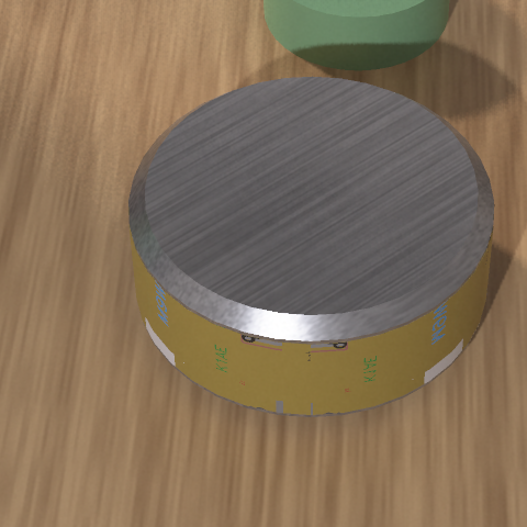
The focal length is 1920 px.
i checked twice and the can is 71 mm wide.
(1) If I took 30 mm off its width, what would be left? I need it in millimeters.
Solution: It works out to 41 mm.
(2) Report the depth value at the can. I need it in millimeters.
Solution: 375 mm from the camera.
